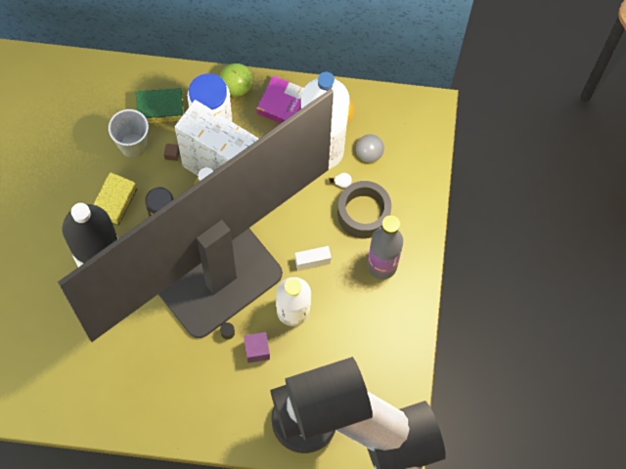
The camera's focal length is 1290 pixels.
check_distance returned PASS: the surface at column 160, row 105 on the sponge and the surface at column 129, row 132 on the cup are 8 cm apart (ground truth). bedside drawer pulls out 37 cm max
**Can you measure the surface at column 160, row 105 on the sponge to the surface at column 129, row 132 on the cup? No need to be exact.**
8 cm

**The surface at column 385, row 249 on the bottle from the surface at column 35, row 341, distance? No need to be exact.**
Approximately 66 cm

